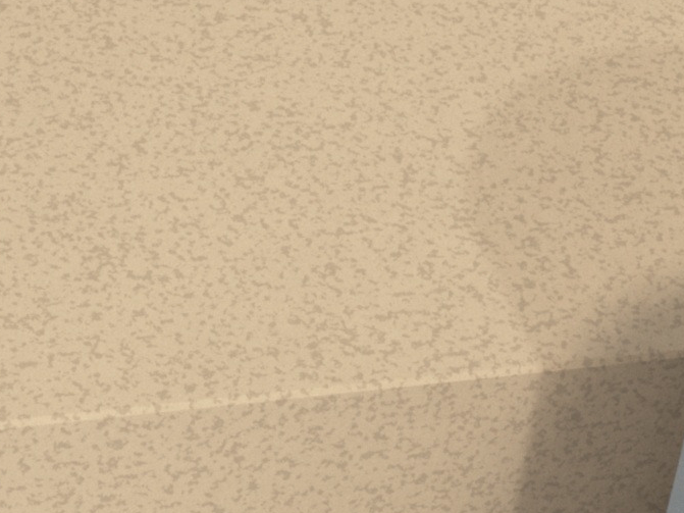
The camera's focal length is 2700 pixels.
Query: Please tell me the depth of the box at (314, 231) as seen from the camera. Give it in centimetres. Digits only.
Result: 40
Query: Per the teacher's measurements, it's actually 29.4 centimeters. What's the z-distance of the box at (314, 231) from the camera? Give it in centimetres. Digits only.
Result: 29.4
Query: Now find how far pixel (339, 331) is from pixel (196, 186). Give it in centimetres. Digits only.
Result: 2.7
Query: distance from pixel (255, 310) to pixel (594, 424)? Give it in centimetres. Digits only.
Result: 3.9
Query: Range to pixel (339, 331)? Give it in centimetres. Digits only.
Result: 28.2
